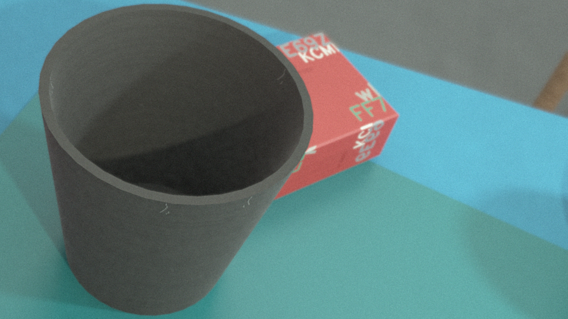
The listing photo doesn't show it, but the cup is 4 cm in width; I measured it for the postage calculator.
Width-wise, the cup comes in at 4 cm.
